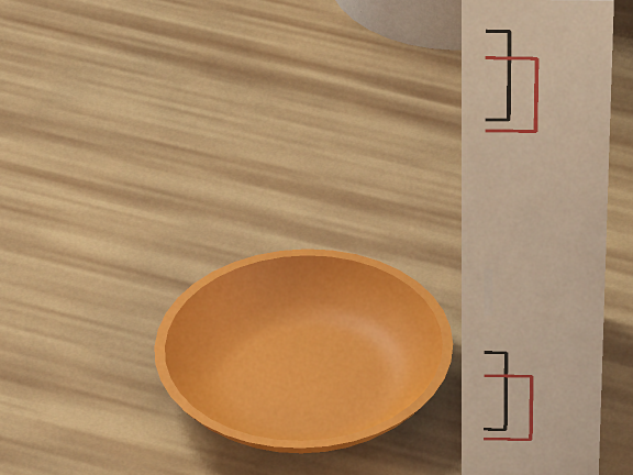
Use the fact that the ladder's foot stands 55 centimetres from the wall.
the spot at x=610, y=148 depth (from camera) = 116 centimetres.
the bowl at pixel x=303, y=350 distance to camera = 108.5 centimetres.
